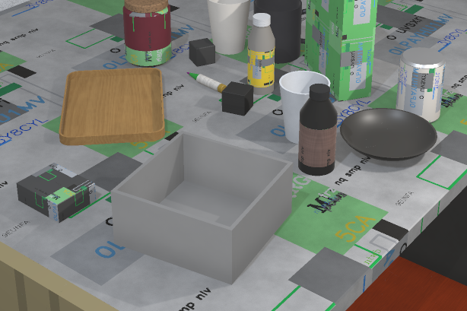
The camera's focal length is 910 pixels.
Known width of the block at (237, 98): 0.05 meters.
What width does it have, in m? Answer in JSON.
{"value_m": 0.05}
